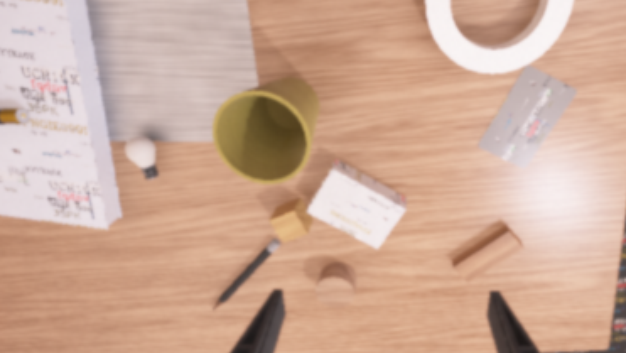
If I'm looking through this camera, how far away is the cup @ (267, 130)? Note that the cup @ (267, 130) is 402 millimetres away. 402 millimetres.
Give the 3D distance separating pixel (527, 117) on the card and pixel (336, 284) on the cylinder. ~258 millimetres.
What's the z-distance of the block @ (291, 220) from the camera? ~434 millimetres.
